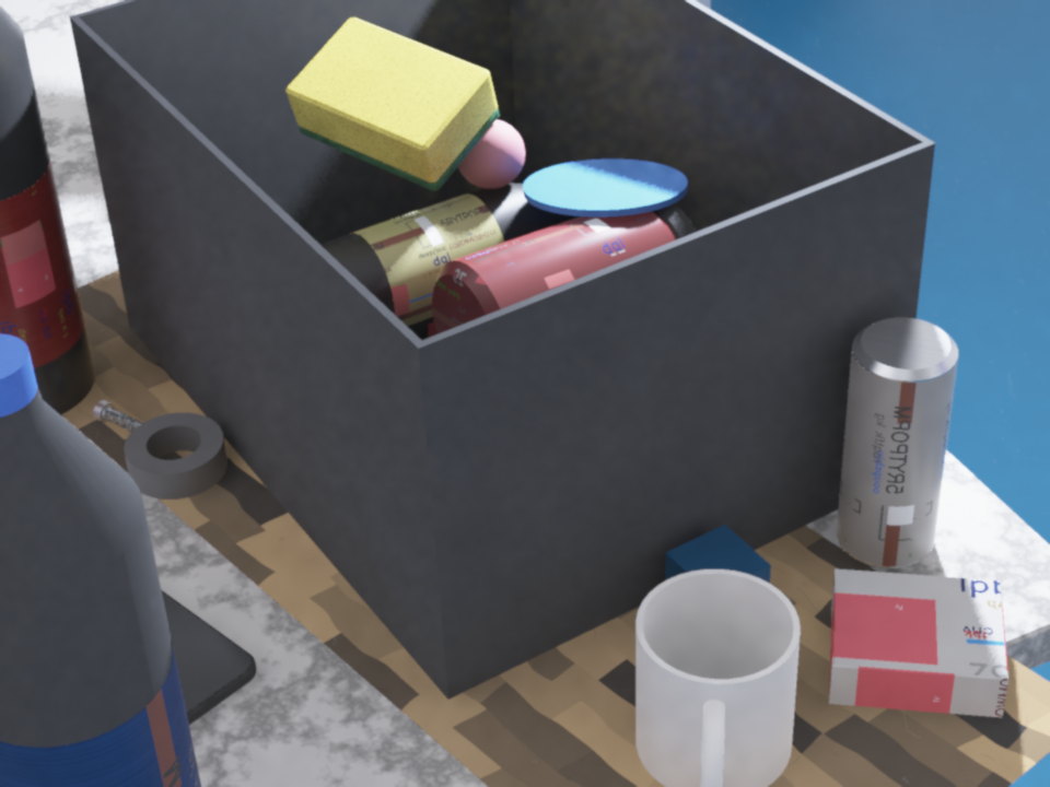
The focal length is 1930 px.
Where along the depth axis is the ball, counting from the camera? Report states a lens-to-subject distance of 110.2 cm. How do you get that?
Depth ≈ 110.2 cm (from the question)
Answer: 110.2 cm
